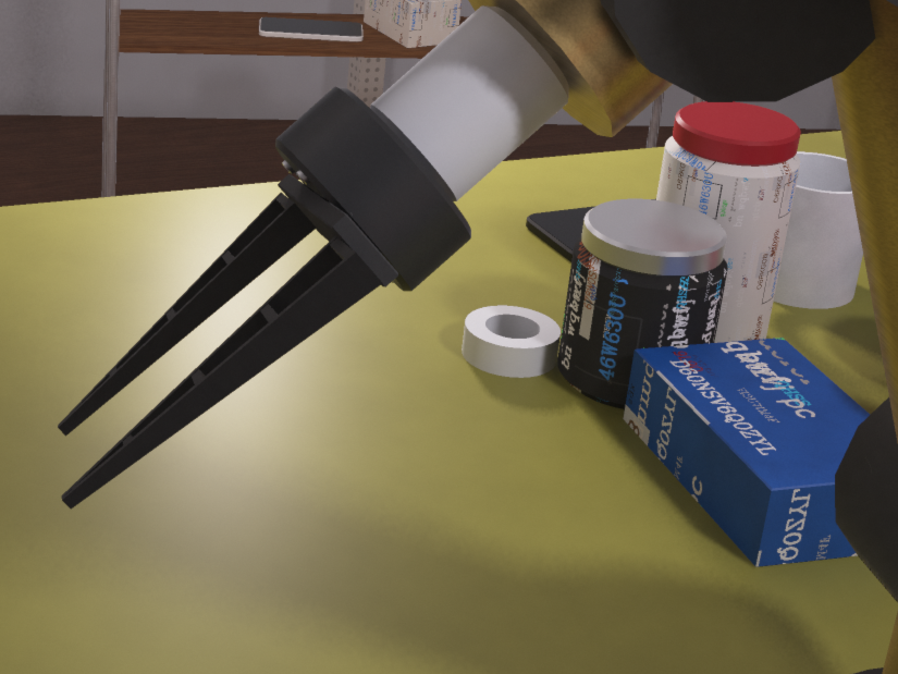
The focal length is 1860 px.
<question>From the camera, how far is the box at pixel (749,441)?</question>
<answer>92.3 centimetres</answer>
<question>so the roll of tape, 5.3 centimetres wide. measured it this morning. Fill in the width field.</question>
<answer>5.3 centimetres</answer>
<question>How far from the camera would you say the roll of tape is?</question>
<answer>106.5 centimetres</answer>
